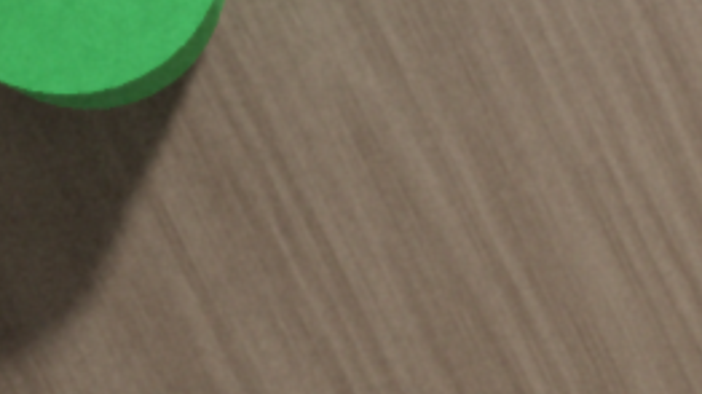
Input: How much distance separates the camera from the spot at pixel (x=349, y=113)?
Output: 0.104 m.
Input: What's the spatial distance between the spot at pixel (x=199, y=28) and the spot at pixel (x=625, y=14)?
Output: 0.036 m.
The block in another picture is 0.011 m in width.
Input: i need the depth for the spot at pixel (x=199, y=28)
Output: 0.091 m.
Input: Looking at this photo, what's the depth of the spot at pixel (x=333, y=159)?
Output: 0.104 m.
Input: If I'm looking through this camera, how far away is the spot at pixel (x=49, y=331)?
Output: 0.102 m.
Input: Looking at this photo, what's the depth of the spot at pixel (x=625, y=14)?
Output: 0.106 m.
